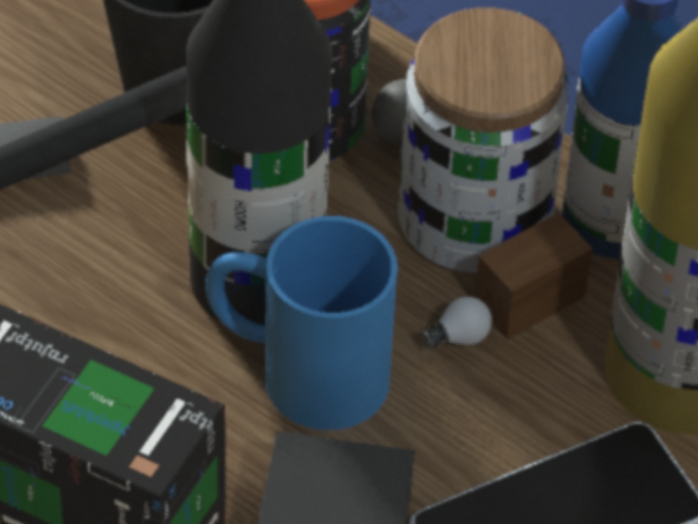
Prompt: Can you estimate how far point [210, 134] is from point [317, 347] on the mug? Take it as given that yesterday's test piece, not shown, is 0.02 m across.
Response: ~0.13 m

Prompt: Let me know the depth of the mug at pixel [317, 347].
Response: The mug at pixel [317, 347] sits about 1.61 m away.

